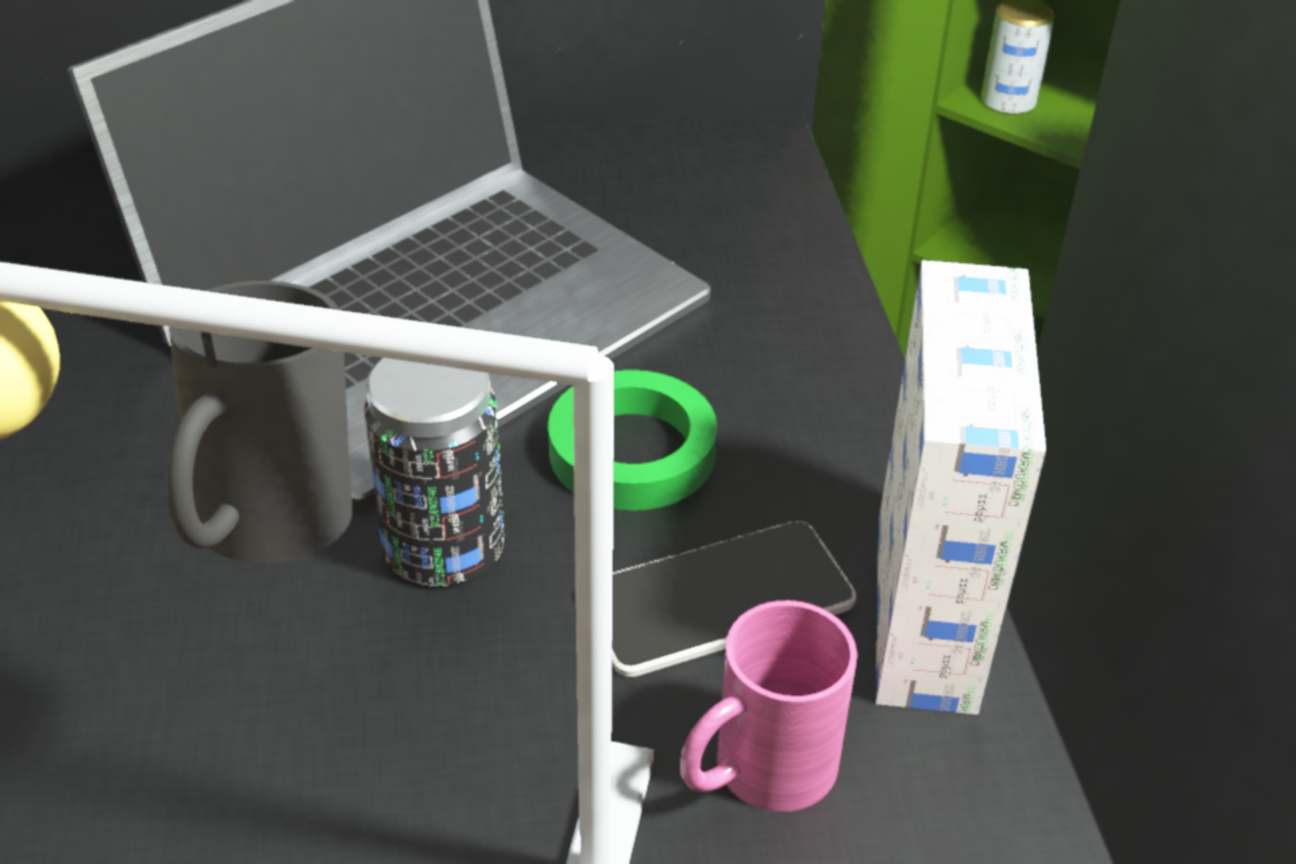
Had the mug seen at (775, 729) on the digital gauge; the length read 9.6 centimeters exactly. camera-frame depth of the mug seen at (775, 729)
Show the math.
Real span ~ 9.6 cm (given)
Edge pixels: (748, 802), (803, 604)
Apparent span = sqrt((803 - 748)**2 + (802 - 604)**2) = 205 px
Focal length ~ 1600 px
Depth = focal length * real span / apparent span = 1600 * 9.6 / 205 = 74.9 cm
